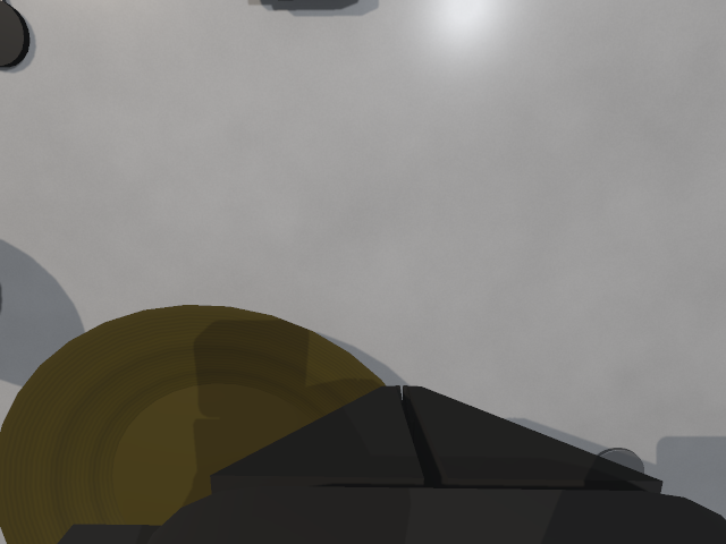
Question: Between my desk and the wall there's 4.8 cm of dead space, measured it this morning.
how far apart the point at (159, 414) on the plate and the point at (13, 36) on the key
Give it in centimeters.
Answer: Around 15.7 cm, point to point.

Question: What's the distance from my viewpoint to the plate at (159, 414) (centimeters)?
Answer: About 18.5 cm.

